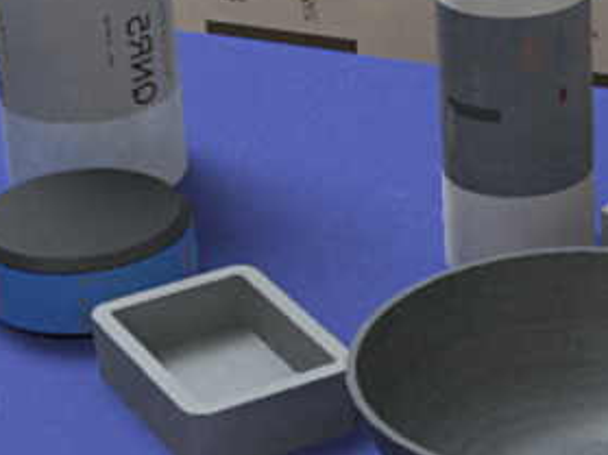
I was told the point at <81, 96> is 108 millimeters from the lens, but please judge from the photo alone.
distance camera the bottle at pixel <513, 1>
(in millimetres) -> 977 millimeters
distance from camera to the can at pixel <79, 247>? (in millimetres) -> 1013 millimeters
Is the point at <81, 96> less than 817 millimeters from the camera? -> no
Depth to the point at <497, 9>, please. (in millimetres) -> 980 millimeters
